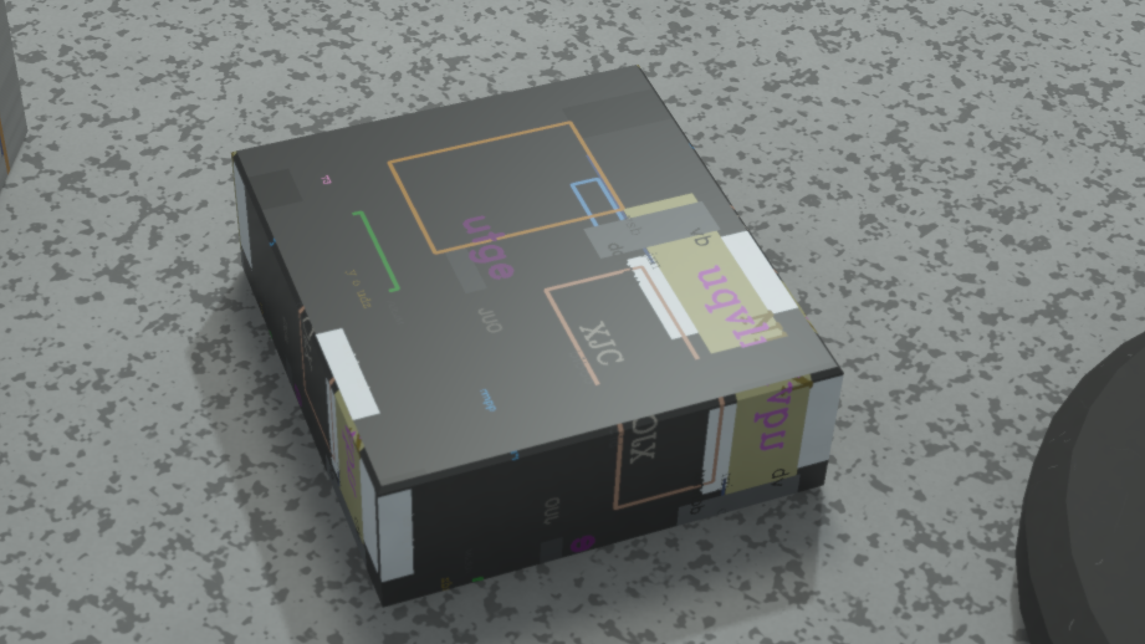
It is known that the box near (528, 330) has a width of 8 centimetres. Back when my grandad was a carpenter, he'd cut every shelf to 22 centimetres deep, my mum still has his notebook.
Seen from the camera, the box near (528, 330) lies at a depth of 34 centimetres.
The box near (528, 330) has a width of 8 centimetres.
